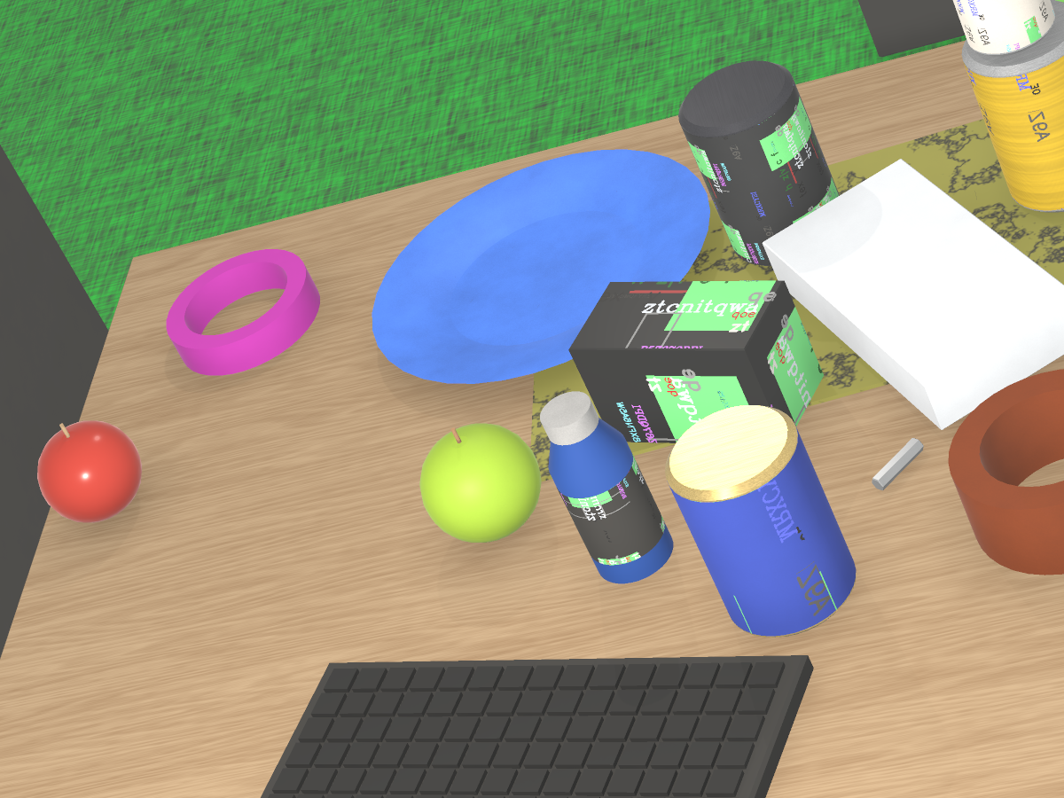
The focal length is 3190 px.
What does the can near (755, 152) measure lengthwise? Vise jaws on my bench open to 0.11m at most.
About 0.11m.

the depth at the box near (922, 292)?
About 1.85m.

